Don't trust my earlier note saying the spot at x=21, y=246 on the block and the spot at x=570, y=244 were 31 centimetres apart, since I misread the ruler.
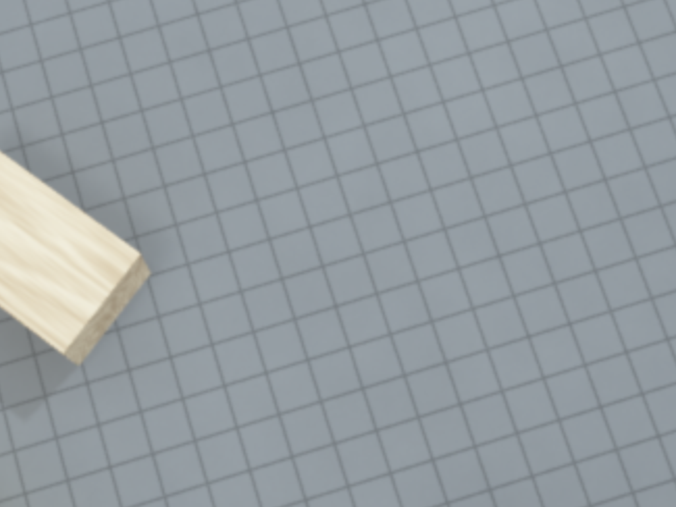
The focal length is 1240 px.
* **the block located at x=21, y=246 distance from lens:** 32.2 centimetres
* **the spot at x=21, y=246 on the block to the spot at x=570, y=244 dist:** 15 centimetres
